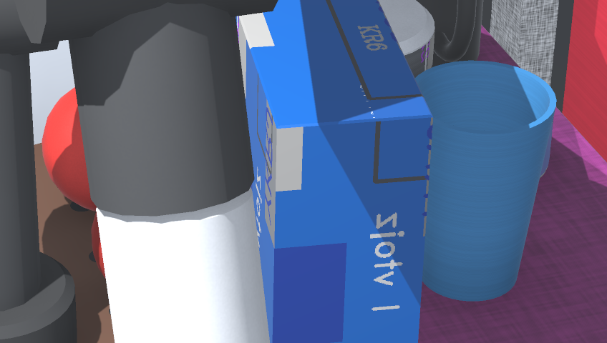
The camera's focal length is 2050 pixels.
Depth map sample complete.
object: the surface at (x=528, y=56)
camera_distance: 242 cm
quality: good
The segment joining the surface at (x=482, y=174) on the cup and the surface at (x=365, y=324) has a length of 12 cm.
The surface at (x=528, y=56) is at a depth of 242 cm.
